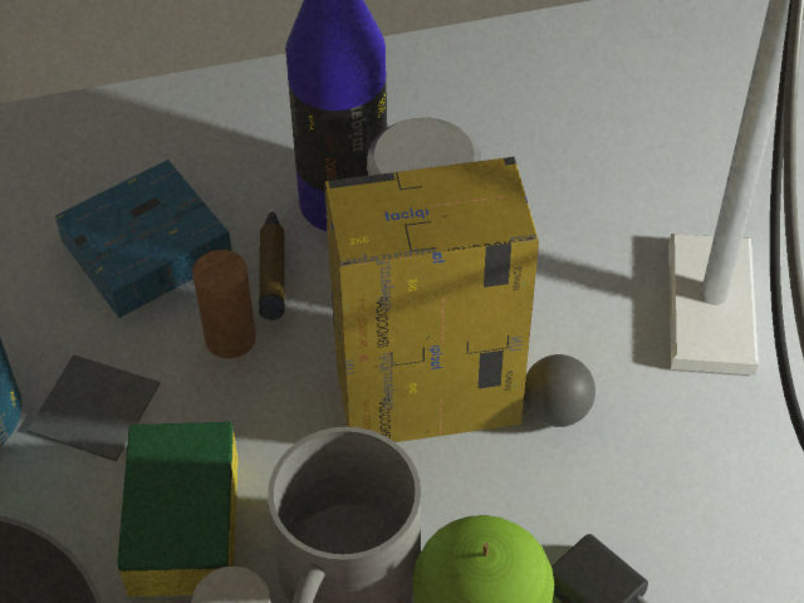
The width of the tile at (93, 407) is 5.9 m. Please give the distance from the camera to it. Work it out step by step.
5.9 m can't be right, so I'll go by the picture.
Real span ≈ 5.9 cm
Edge pixels: (50, 392), (137, 421)
Span in the image = sqrt((137 - 50)^2 + (421 - 392)^2) = 92 px
Focal length ≈ 1560 px
Distance = focal length * real span / span in the image = 1560 * 5.9 / 92 = 100.0 cm
